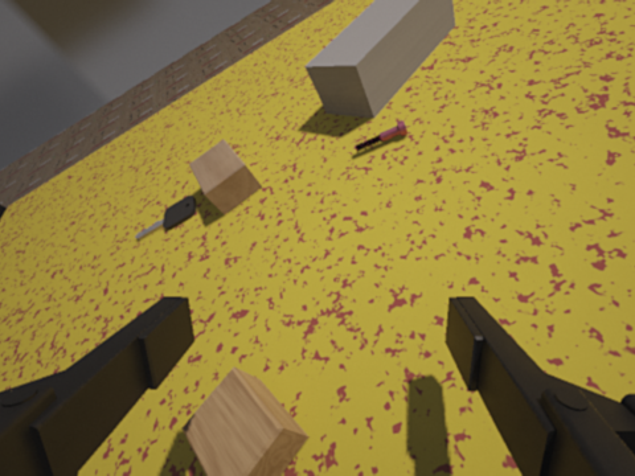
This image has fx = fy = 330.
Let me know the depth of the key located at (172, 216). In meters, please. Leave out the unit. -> 0.264
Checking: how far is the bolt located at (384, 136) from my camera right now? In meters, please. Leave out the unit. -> 0.205
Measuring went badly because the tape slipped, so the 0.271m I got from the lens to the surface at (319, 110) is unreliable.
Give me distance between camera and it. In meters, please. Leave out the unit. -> 0.276
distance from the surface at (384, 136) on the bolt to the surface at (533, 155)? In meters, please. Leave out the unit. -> 0.086
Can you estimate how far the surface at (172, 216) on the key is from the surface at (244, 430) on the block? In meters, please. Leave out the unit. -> 0.192
